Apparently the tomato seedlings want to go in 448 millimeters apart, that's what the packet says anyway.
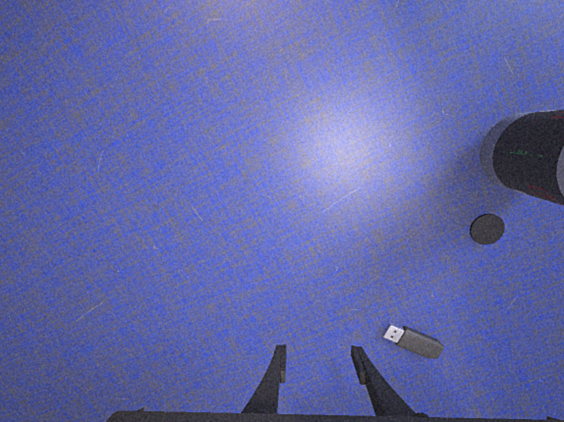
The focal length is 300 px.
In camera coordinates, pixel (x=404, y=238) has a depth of 220 millimeters.
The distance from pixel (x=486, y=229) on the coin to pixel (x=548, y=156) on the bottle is 81 millimeters.
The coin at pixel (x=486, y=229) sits 211 millimeters from the camera.
